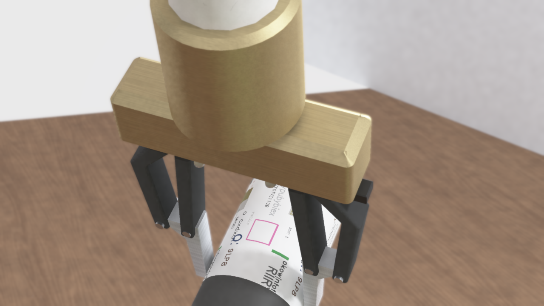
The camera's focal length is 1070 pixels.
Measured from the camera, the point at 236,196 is 3.52 meters away.
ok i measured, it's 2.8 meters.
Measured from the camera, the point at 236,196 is 2.8 meters away.
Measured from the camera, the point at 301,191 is 0.36 meters away.
